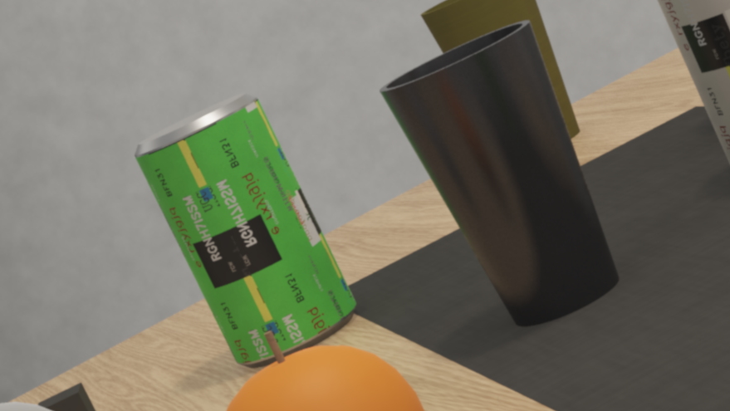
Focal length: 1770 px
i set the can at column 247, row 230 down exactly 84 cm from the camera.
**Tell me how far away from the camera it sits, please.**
84 cm

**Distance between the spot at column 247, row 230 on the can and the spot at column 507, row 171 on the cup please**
approx. 19.5 cm

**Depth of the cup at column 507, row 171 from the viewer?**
approx. 68.1 cm

